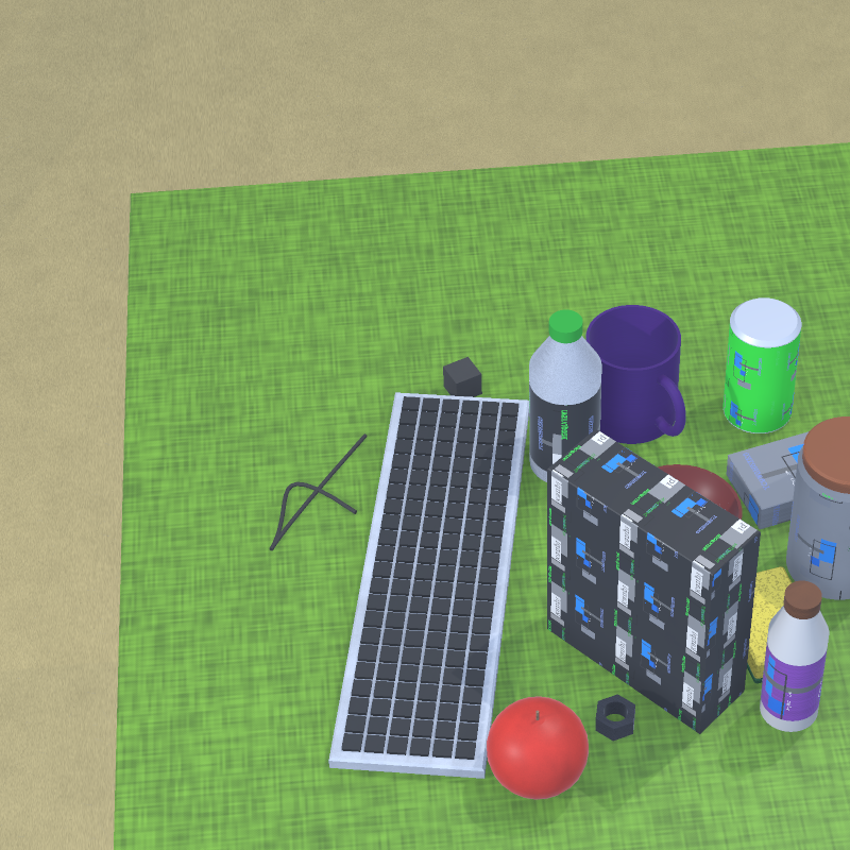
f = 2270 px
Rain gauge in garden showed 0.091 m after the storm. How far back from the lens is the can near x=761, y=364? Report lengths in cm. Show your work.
Real size ≈ 13.2 cm
Endpoints: (753, 433), (768, 298)
Size in the image = sqrt((768 - 753)^2 + (433 - 298)^2) = 136 px
Distance = focal length * real size / size in the image = 2270 * 13.2 / 136 = 220.3 cm
